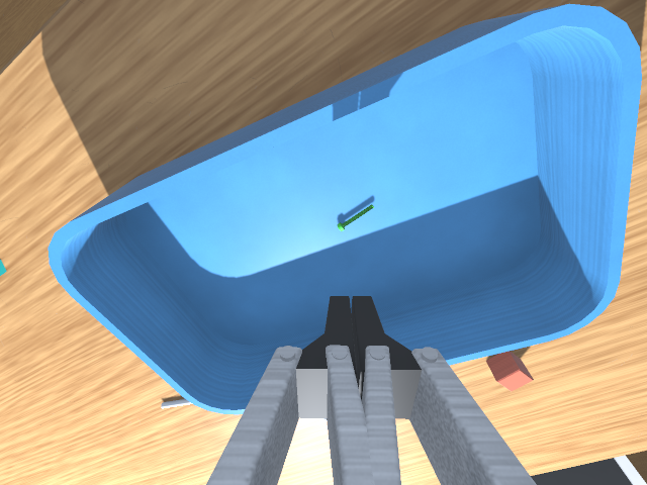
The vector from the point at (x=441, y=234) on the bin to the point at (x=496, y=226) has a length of 0.04 m.
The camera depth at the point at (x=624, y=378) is 0.3 m.
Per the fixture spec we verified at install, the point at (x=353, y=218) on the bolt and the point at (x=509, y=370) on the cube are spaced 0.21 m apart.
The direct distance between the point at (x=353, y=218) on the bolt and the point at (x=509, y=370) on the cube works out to 0.21 m.
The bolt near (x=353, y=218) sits 0.21 m from the camera.
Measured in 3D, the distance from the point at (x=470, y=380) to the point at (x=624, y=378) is 0.16 m.
